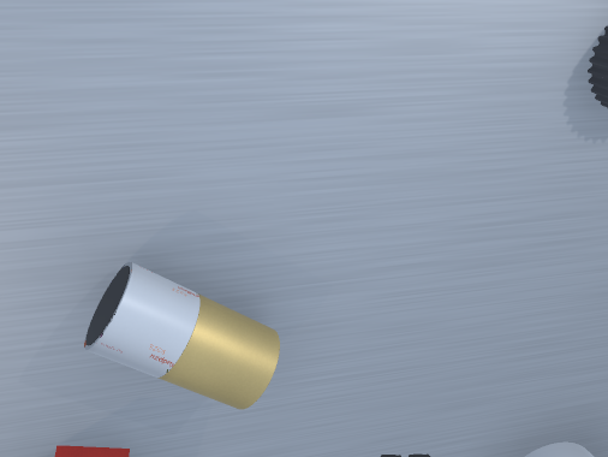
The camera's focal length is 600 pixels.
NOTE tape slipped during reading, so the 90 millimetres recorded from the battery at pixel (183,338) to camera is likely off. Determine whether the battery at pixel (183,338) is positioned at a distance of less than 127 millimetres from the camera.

No.

